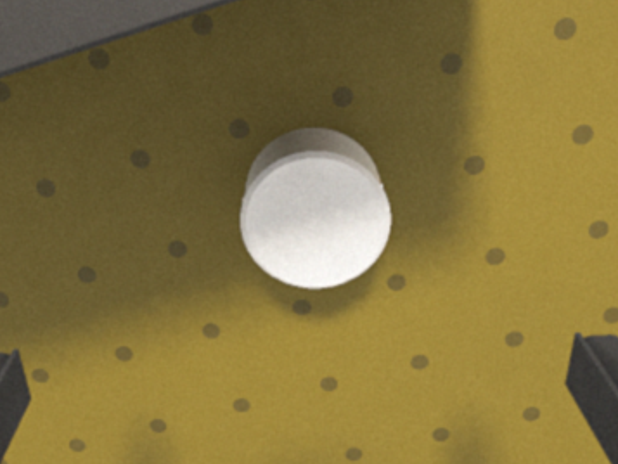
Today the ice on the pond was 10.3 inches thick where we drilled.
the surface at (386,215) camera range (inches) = 6.5
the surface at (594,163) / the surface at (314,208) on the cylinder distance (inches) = 3.3
